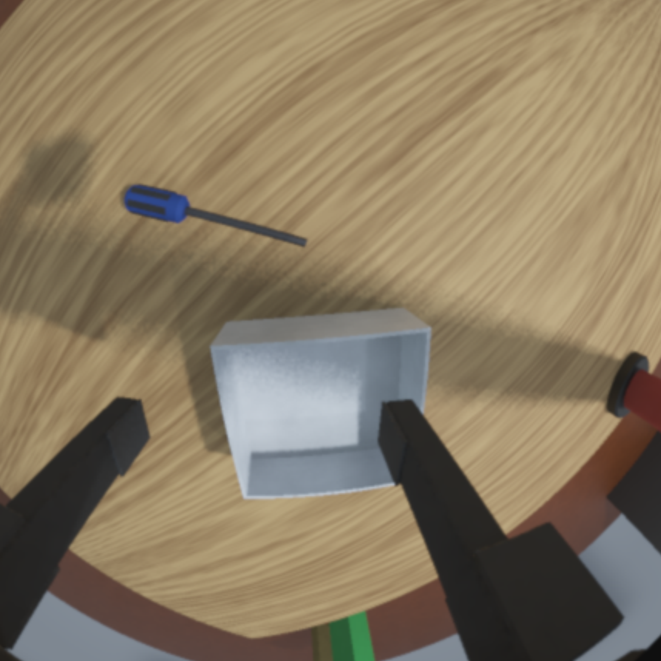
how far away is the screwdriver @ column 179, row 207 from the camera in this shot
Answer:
15.4 centimeters.
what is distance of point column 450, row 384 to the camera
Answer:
23.6 centimeters.
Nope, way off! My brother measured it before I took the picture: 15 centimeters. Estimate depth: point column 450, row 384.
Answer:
15 centimeters.
